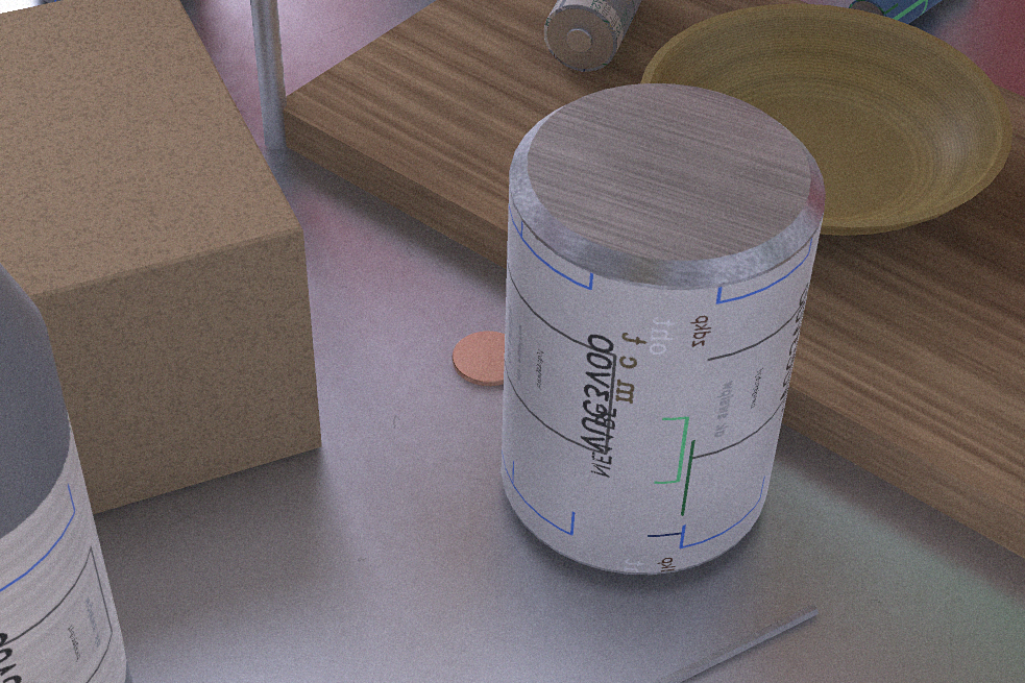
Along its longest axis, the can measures 12.6 cm.
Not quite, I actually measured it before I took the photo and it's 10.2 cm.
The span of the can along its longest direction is 10.2 cm.
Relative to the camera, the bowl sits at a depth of 45.7 cm.
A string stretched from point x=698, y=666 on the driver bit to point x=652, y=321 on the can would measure 8 cm.
